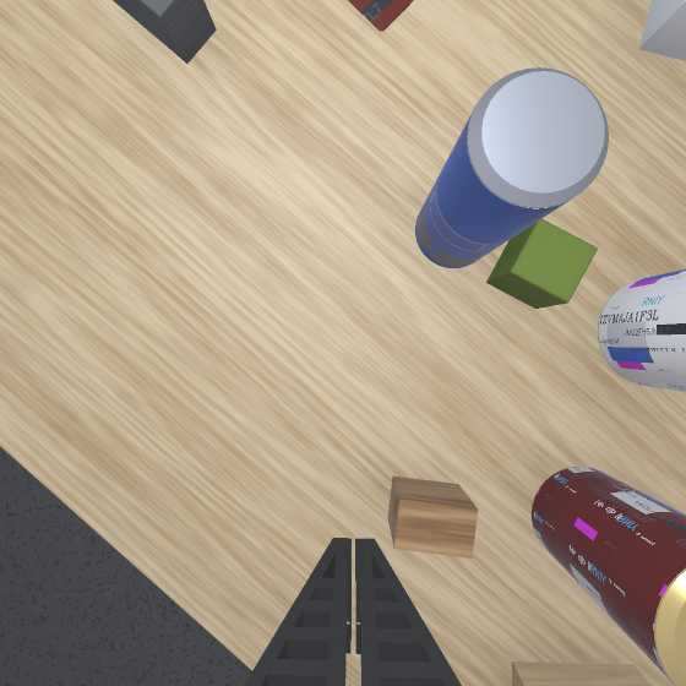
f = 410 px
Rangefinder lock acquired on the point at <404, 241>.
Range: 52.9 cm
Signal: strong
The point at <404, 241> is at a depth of 52.9 cm.
